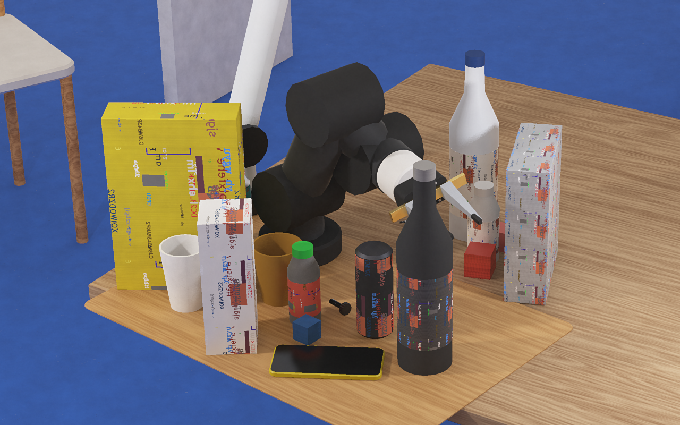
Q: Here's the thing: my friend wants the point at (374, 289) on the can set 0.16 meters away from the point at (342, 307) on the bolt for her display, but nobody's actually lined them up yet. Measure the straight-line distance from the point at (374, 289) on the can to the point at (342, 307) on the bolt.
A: 0.11 meters.
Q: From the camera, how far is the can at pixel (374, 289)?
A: 2.46 meters.
